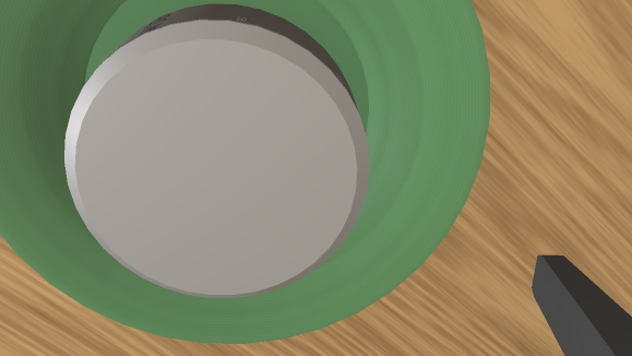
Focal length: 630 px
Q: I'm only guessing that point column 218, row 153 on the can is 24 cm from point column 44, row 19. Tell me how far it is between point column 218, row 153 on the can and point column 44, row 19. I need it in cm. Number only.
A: 6.7
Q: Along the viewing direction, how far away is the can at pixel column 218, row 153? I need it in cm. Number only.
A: 17
